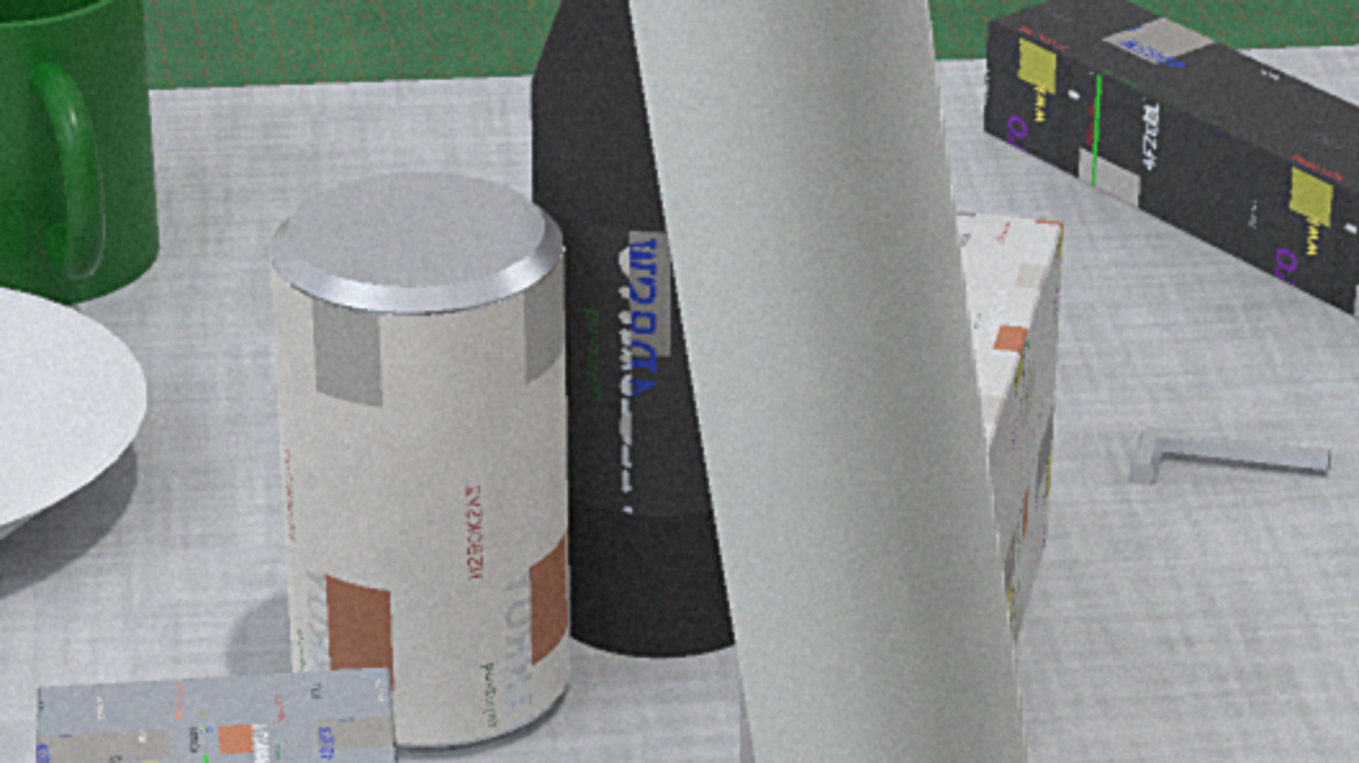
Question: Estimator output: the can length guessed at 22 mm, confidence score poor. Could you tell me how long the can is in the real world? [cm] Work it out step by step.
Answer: Distance ≈ 100.7 cm
Endpoints: (415, 173), (424, 751)
Apparent span = √((424 - 415)² + (751 - 173)²) = 578 px
Focal length ≈ 4360 px
Physical span = distance × apparent span / focal length = 100.7 × 578 / 4360 = 13.3 cm
